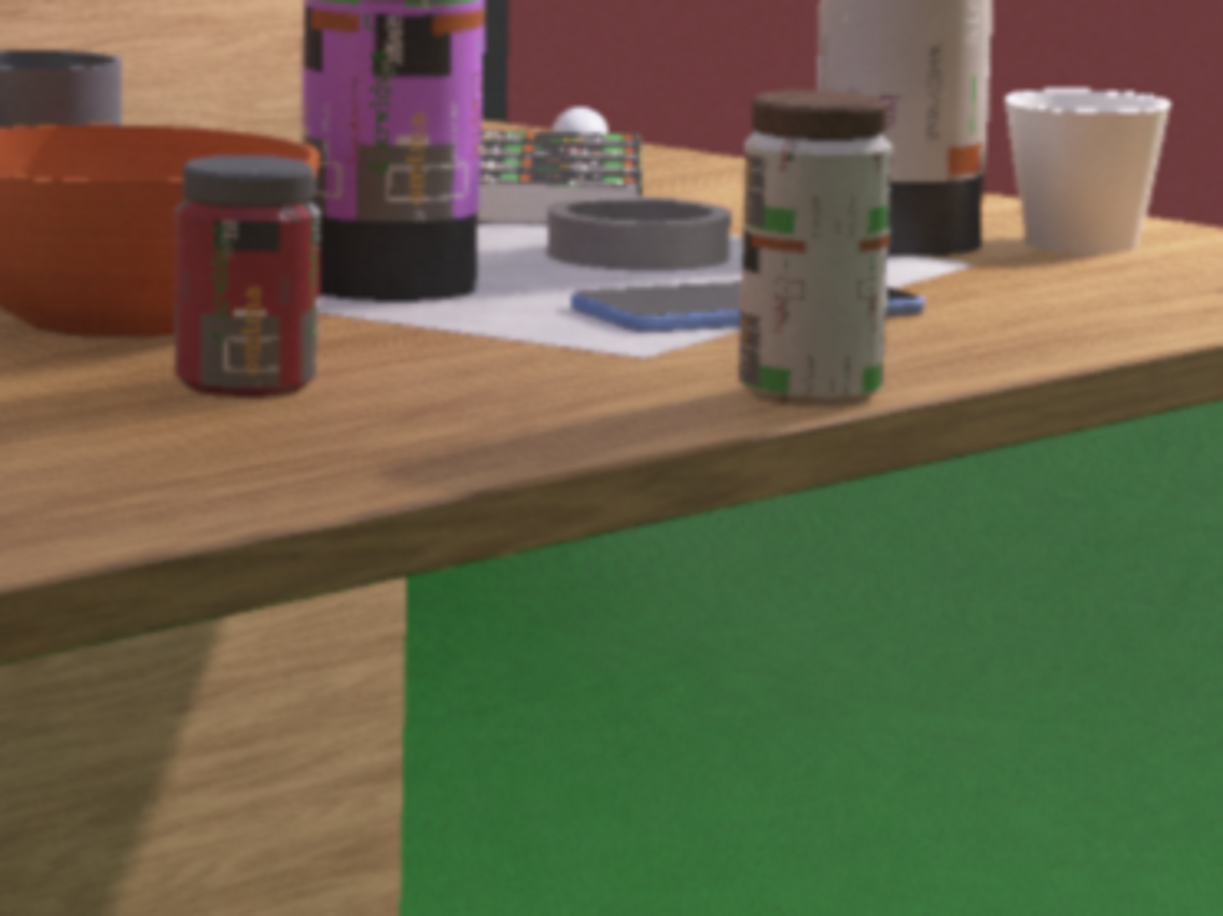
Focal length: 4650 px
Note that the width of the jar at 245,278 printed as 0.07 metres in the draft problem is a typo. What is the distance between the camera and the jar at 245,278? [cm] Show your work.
Physical span ≈ 6.2 cm
Endpoints: (176, 276), (318, 276)
Span in the image = 318 − 176 = 142 px
Distance = focal length × physical span / span in the image = 4650 × 6.2 / 142 = 203.0 cm
